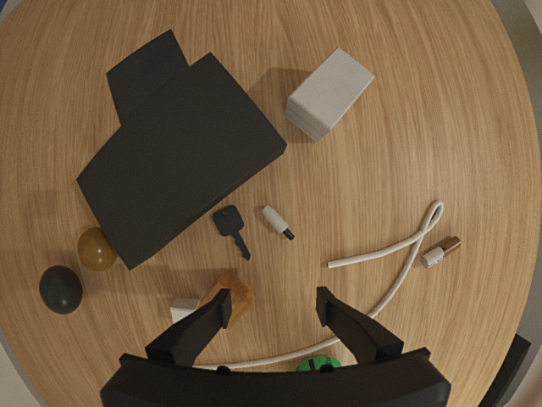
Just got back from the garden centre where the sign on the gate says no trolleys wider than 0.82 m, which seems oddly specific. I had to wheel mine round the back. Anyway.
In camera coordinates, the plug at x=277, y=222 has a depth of 0.181 m.
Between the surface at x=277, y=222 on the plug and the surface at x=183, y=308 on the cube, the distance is 0.112 m.
